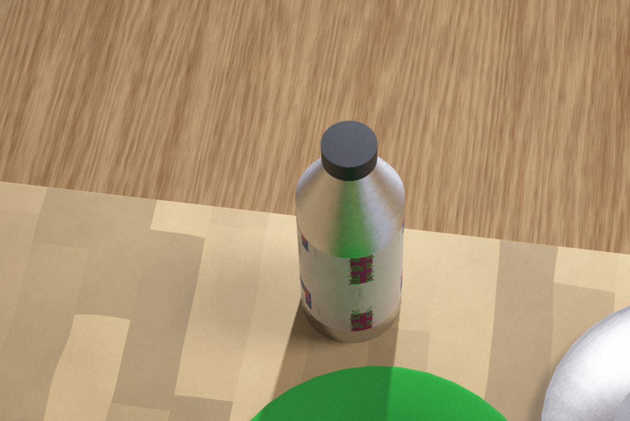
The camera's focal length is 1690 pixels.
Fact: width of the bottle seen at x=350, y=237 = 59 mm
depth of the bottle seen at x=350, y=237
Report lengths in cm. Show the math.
True size = 5.9 cm (as stated)
Edge pixels: (297, 234), (403, 229)
Size in the image = √((403 - 297)² + (234 - 229)²) = 106 px
Depth = focal length × true size / size in the image = 1690 × 5.9 / 106 = 94.1 cm
